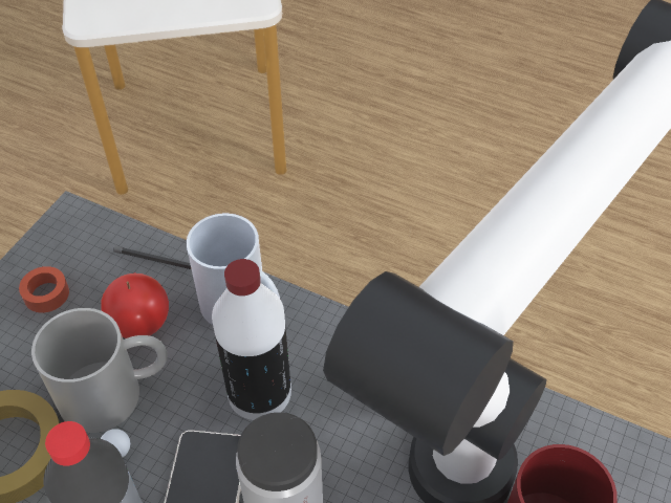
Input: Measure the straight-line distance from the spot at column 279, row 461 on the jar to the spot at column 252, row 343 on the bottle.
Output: approx. 12.1 centimetres
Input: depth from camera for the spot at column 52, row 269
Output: approx. 98.2 centimetres
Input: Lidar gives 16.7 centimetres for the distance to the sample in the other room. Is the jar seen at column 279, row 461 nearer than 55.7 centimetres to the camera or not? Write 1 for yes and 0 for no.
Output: 0
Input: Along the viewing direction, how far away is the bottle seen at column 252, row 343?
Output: approx. 77.6 centimetres
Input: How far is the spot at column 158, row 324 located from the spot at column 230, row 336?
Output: approx. 17.3 centimetres
